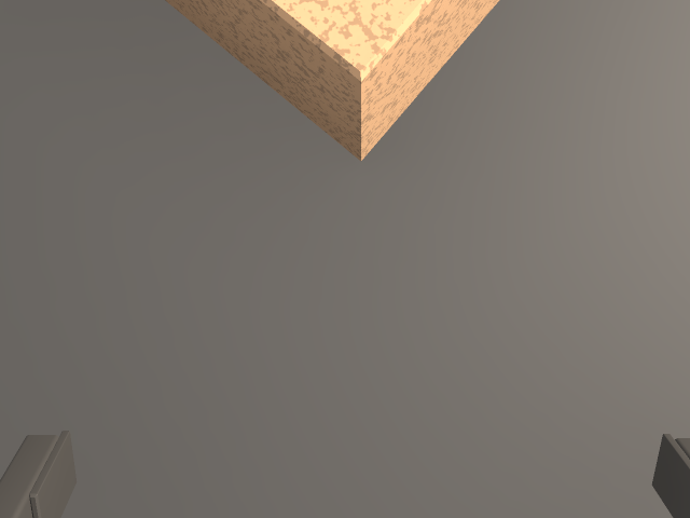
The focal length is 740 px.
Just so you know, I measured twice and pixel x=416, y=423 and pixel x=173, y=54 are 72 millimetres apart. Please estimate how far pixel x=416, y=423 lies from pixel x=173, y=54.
72 millimetres
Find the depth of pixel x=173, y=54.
123 millimetres
